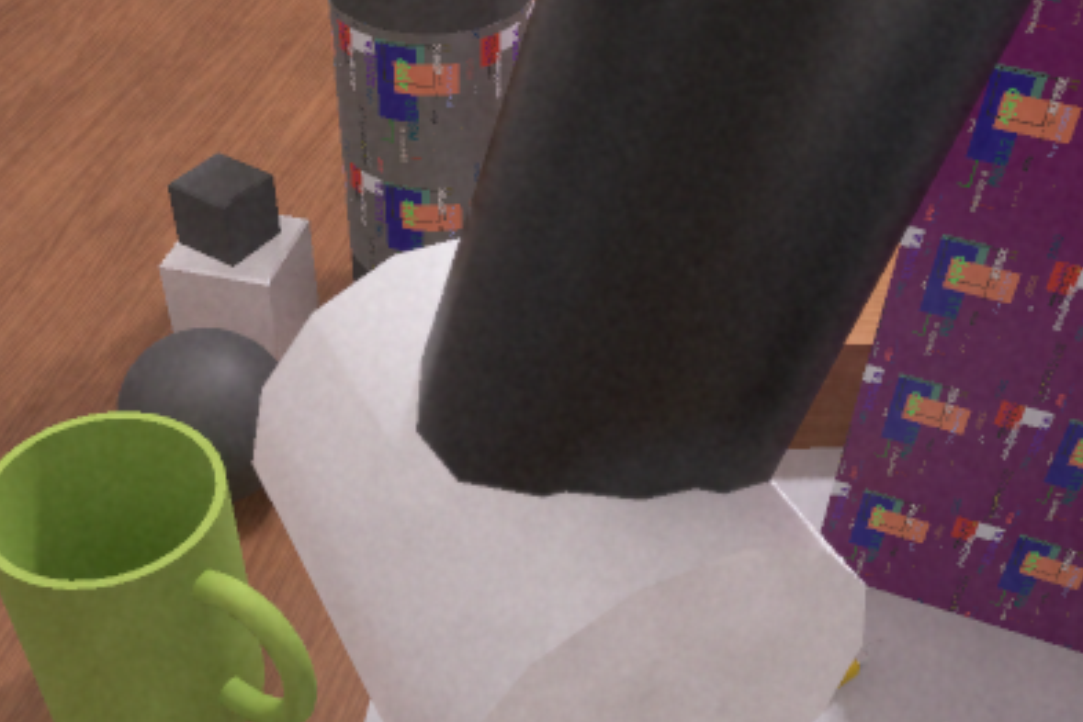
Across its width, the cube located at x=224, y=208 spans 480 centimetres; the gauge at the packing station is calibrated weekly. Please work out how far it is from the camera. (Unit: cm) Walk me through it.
480 centimetres can't be right, so I'll go by the picture.
Physical size ≈ 4.6 cm
Endpoints: (179, 239), (271, 178)
Size in the image = √((271 − 179)² + (239 − 178)²) = 110 px
Focal length ≈ 1290 px
Depth = focal length × physical size / size in the image = 1290 × 4.6 / 110 = 53.9 cm
